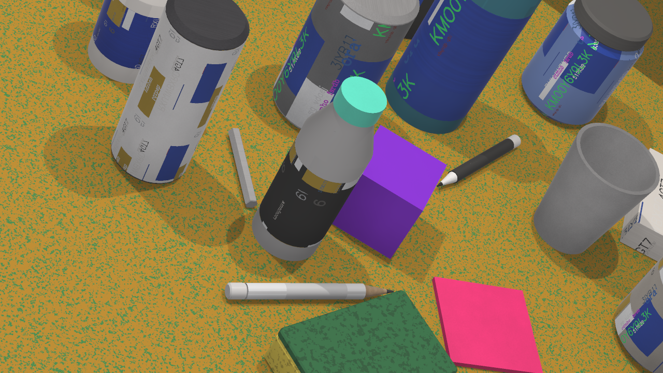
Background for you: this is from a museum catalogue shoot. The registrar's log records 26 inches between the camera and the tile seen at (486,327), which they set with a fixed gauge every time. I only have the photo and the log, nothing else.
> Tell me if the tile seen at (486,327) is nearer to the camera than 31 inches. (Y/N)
Y
